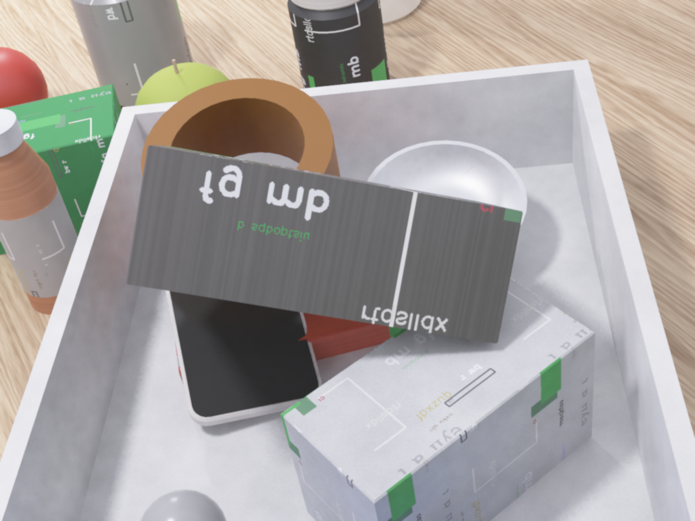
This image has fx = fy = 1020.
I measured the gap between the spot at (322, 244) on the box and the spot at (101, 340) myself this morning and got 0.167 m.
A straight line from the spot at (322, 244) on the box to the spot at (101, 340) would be 0.167 m long.
